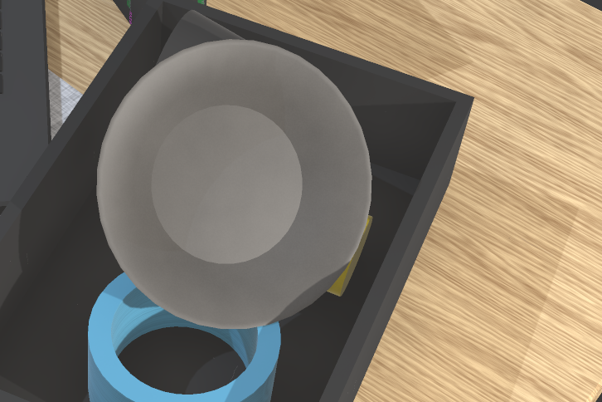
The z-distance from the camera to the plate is 78.4 cm.
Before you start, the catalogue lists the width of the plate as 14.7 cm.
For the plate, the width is 14.7 cm.
